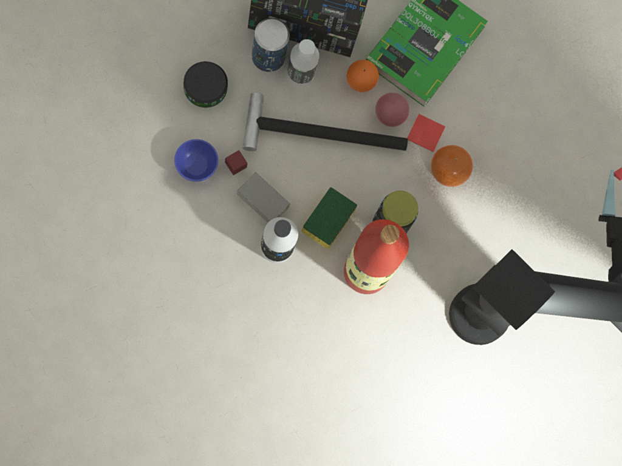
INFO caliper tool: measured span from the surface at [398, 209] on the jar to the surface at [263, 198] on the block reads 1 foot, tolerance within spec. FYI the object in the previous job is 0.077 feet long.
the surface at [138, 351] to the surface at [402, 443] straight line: 2 feet.
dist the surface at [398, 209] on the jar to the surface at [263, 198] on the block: 1 foot.
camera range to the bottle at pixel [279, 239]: 9 feet.
